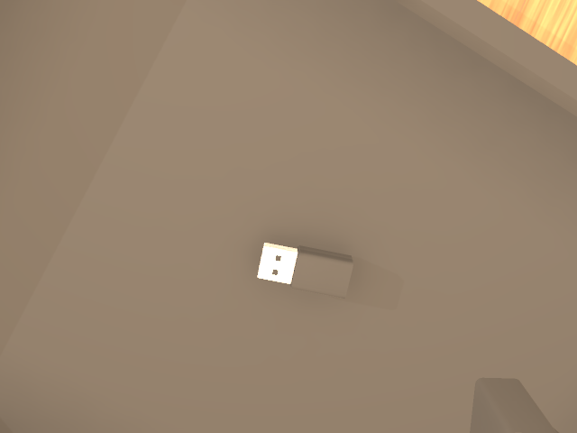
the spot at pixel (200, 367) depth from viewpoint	245 millimeters
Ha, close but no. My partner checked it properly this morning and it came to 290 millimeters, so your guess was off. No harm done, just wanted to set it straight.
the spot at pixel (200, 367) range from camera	290 millimeters
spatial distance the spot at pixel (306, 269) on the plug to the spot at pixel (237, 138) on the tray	60 millimeters
